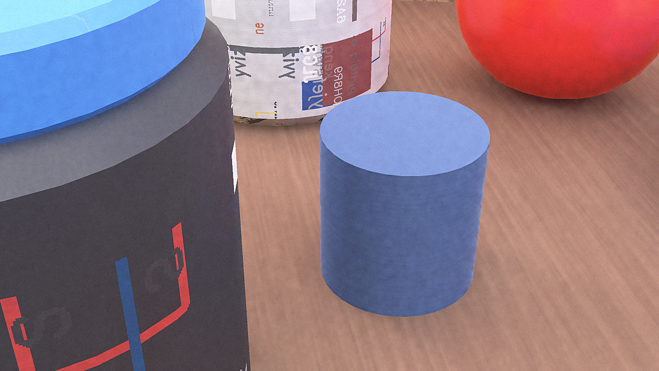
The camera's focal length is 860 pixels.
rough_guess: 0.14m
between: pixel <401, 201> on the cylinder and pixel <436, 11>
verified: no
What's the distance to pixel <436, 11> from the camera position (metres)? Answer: 0.37m.
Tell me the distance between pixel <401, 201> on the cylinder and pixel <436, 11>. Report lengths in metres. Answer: 0.2m.
